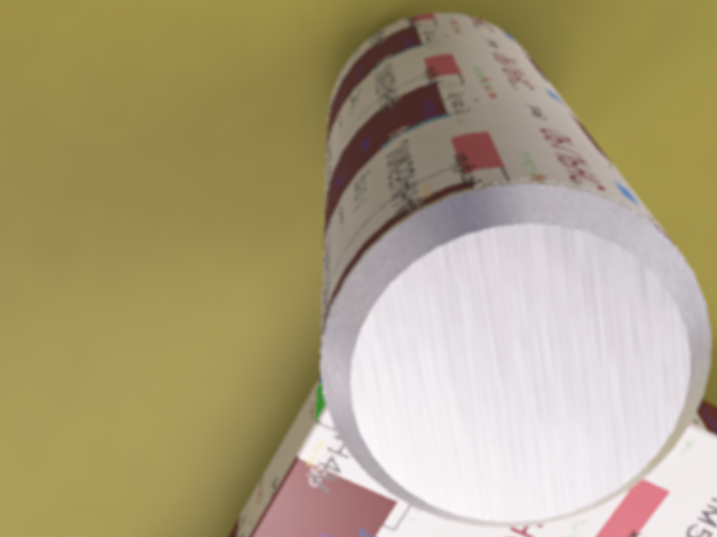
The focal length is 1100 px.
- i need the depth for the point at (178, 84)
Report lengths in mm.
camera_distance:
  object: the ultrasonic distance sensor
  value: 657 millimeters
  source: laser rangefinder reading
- 266 millimeters
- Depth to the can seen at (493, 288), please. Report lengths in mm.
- 142 millimeters
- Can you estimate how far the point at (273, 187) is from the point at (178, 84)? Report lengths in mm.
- 35 millimeters
